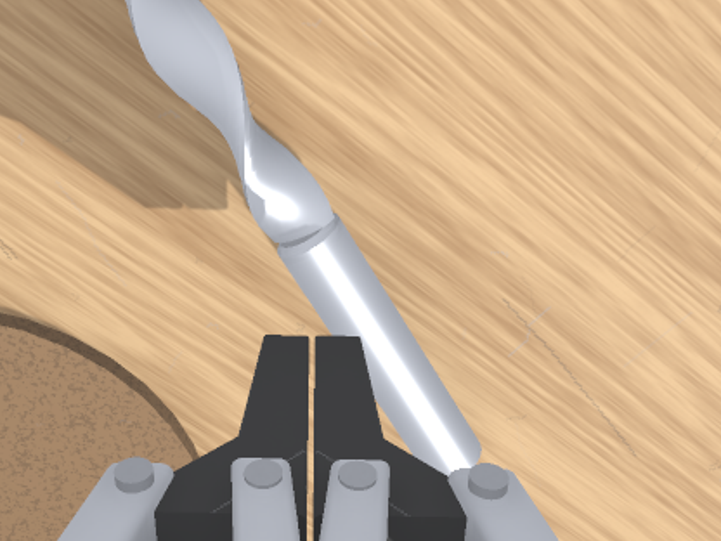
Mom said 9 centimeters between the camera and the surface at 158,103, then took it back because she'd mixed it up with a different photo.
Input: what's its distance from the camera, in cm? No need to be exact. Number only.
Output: 15
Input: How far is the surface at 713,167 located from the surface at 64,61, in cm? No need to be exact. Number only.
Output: 11
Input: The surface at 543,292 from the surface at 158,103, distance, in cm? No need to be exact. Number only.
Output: 8
